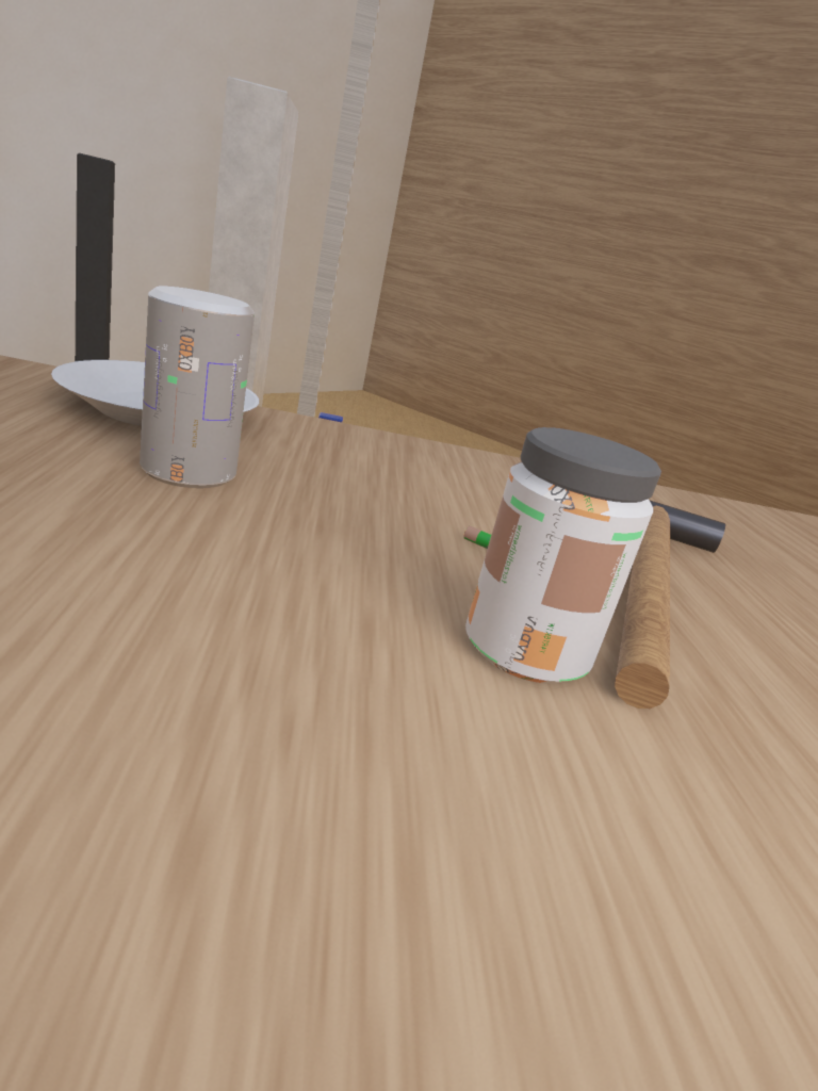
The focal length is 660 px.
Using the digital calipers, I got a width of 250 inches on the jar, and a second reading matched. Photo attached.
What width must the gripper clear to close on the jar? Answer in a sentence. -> Roughly 2.5 inches. The 250 inches figure must have the wrong number or unit.
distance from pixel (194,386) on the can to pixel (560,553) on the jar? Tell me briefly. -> roughly 10.3 inches
